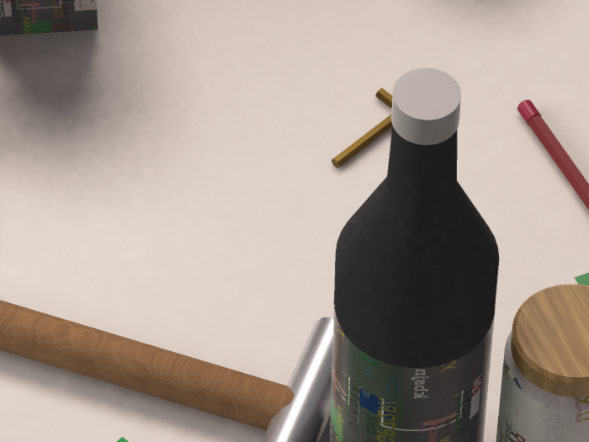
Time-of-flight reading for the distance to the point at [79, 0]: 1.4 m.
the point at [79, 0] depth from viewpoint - 1.4 m
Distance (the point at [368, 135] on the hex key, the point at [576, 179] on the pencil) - 0.08 m
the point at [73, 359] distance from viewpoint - 1.3 m
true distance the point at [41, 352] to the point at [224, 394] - 0.07 m
